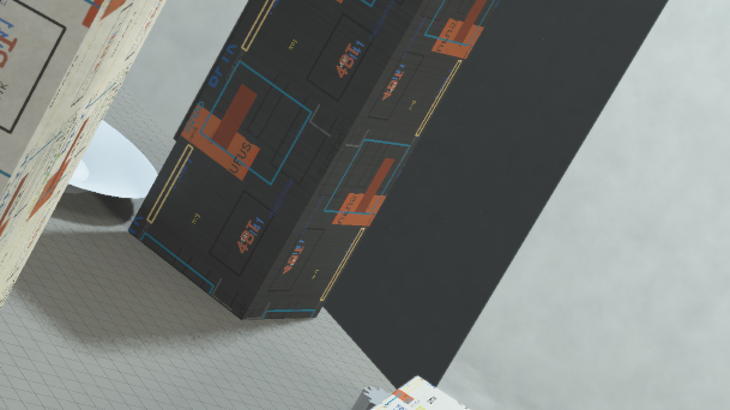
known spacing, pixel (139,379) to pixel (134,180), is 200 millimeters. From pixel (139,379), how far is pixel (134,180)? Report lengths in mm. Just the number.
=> 200
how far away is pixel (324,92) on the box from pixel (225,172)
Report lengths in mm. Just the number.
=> 59
